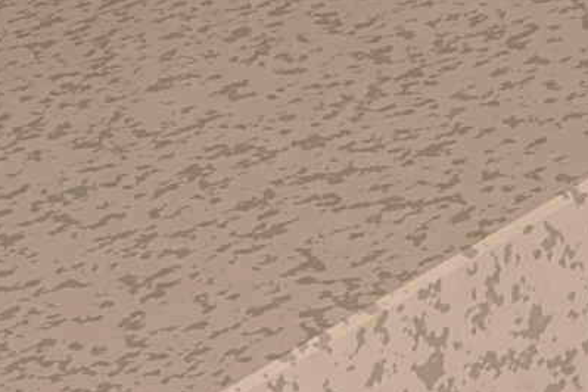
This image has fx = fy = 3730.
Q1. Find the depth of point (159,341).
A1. 32.9 cm

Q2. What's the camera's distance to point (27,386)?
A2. 32.7 cm

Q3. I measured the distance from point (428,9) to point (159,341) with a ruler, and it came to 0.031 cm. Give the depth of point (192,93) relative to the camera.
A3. 38.8 cm

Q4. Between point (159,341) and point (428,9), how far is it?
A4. It looks closer to 7.7 cm, so I'd double-check that 0.031 cm.

